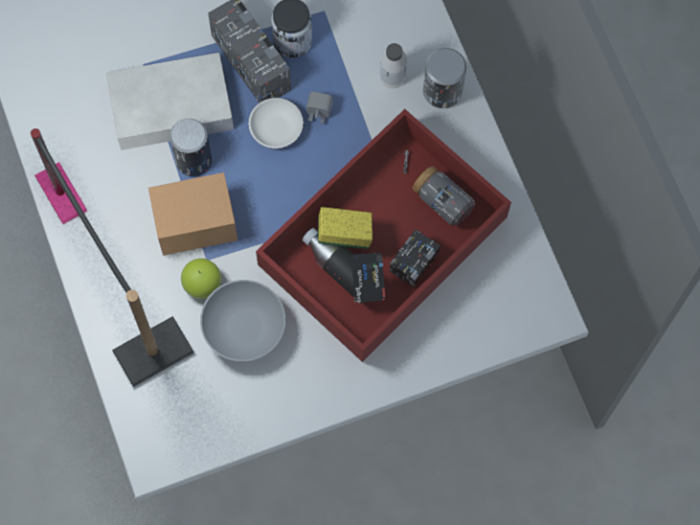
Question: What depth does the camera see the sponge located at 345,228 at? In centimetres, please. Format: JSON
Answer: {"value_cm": 293}

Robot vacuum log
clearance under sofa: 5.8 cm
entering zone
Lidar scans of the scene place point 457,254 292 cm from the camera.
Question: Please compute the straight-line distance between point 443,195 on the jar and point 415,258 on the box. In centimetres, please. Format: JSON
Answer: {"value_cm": 12}

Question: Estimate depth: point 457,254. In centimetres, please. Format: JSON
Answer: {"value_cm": 292}

